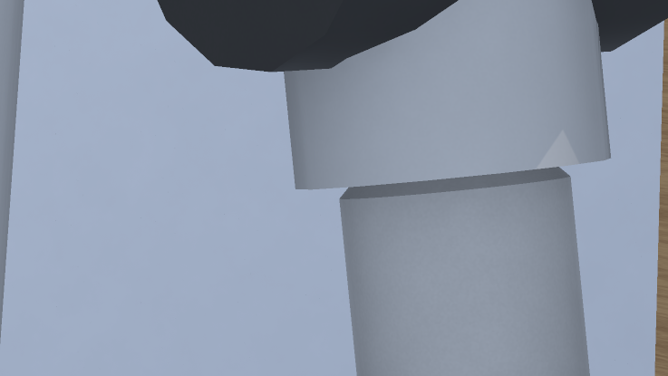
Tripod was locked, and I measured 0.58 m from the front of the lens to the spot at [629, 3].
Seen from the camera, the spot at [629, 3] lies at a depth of 0.58 m.
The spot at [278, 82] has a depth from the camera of 3.11 m.
